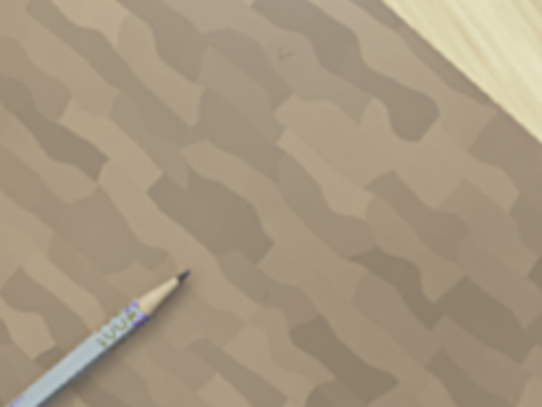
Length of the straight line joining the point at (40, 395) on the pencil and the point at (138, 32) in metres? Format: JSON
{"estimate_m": 0.107}
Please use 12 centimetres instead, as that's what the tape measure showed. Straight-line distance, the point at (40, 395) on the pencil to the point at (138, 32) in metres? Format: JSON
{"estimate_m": 0.12}
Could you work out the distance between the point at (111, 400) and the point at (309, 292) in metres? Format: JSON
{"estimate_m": 0.078}
